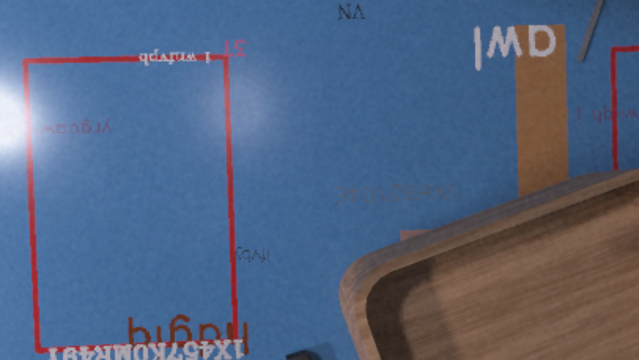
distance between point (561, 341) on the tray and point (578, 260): 2 inches
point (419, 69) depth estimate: 11 inches
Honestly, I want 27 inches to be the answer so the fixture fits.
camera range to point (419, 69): 11 inches
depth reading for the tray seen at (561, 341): 11 inches
